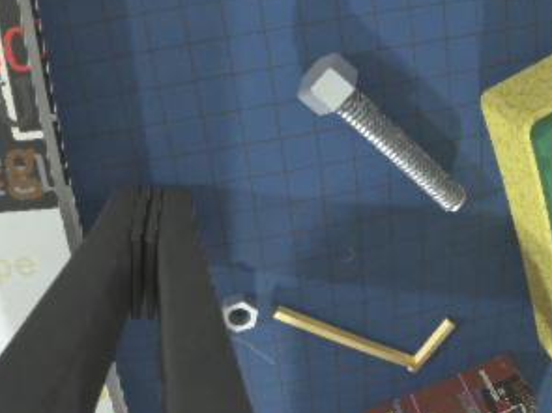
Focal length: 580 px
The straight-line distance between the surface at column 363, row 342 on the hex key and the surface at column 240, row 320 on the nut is 0.04 meters.
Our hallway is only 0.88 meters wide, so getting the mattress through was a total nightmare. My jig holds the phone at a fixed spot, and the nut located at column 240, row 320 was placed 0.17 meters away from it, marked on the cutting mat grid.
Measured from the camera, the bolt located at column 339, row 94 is 0.132 meters away.
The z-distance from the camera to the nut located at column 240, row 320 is 0.17 meters.
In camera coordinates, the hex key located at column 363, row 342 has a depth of 0.179 meters.
